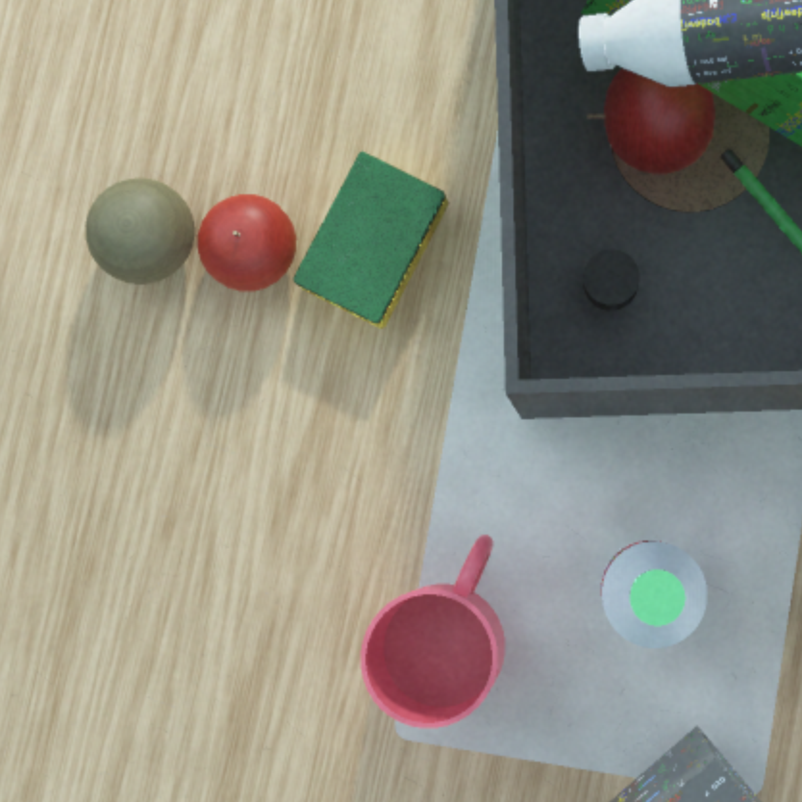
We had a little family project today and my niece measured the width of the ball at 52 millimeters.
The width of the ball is 52 millimeters.
